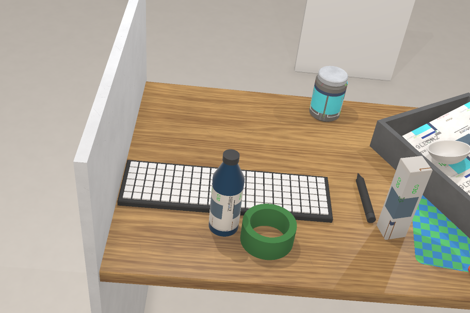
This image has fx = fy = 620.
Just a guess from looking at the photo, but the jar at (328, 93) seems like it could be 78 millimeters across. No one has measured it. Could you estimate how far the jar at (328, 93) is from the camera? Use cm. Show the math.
Actual span ~ 7.5 cm
Opposite edges: (313, 90), (343, 97)
Apparent span = sqrt((343 - 313)**2 + (97 - 90)**2) = 31 px
Distance = focal length * actual span / apparent span = 620 * 7.5 / 31 = 150.0 cm
